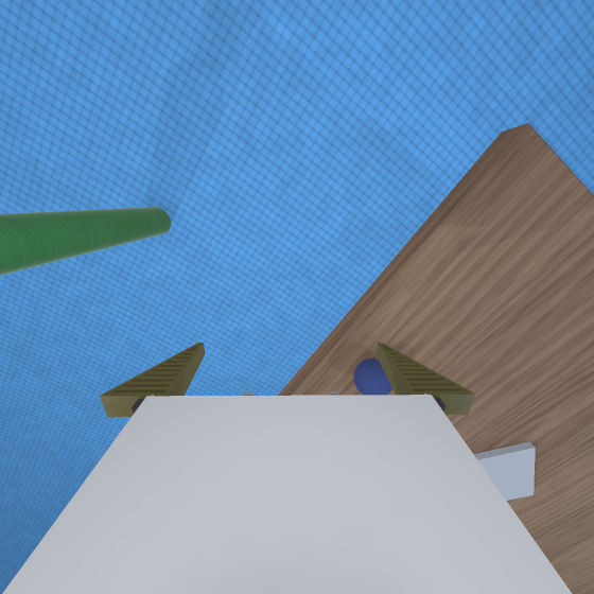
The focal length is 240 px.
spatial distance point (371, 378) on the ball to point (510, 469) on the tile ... 26.6 centimeters
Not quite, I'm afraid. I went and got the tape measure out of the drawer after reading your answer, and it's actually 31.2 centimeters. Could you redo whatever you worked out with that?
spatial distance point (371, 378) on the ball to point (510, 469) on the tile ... 31.2 centimeters
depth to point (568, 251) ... 25.4 centimeters
